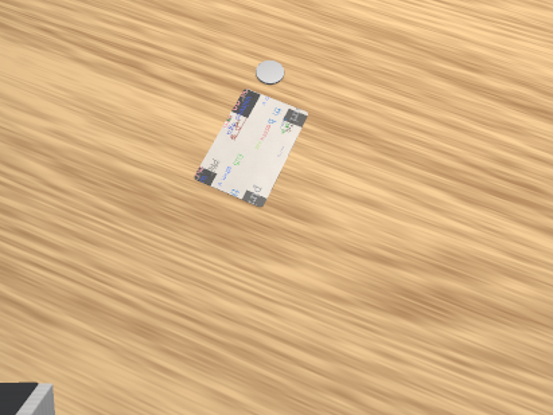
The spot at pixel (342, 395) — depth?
310 mm

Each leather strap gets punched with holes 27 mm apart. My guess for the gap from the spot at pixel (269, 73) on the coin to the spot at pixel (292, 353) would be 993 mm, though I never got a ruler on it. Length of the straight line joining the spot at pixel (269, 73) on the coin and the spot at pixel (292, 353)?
209 mm

